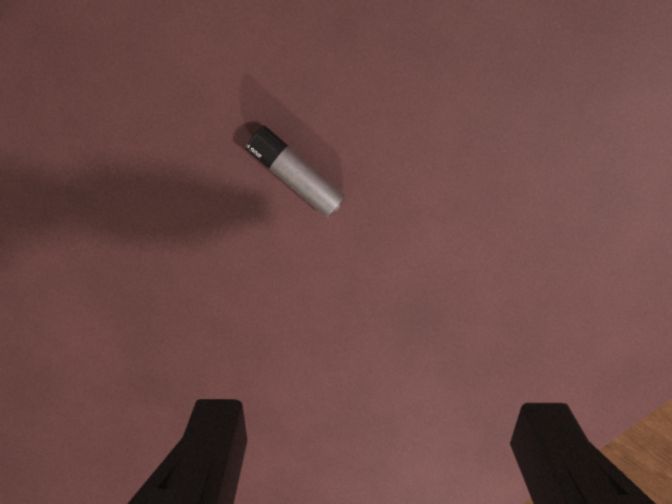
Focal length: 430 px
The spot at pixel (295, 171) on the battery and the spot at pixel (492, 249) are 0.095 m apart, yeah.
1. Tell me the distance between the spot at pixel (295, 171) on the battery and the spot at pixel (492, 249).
0.095 m
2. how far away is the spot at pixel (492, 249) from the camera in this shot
Roughly 0.194 m
